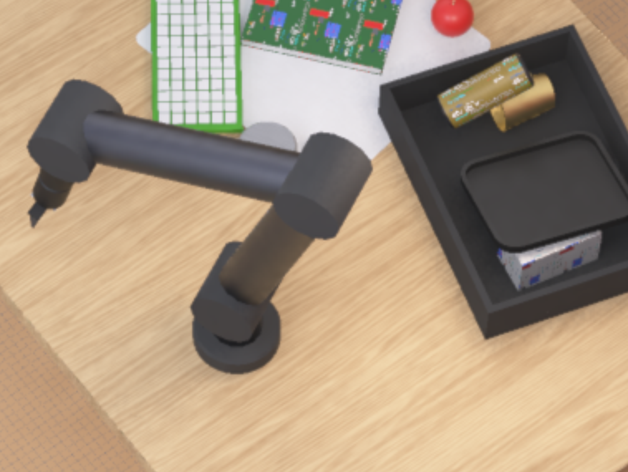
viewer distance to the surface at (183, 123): 5.41 meters
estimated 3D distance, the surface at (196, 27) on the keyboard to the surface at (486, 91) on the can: 0.46 meters
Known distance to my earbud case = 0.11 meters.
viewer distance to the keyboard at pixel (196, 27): 5.5 meters
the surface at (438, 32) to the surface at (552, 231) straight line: 0.41 meters
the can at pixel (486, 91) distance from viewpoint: 5.33 meters
